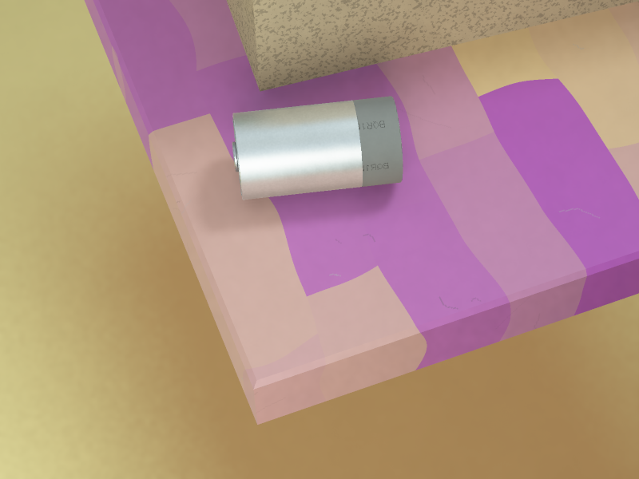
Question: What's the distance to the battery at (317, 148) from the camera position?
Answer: around 0.57 meters

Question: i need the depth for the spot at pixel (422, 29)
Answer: around 0.63 meters

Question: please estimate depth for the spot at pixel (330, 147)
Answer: around 0.57 meters

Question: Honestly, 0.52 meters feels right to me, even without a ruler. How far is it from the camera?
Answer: around 0.57 meters

